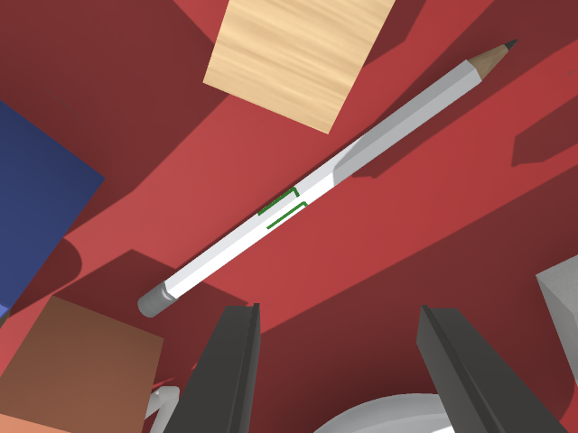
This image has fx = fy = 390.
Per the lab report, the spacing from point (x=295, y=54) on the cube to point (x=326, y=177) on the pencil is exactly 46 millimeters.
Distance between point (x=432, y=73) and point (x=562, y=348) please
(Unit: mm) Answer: Approx. 154 millimeters
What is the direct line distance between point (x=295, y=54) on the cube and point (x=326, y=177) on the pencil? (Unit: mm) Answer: 46 millimeters
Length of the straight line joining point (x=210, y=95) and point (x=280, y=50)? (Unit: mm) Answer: Approx. 39 millimeters
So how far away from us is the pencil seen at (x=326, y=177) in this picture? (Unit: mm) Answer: Approx. 121 millimeters
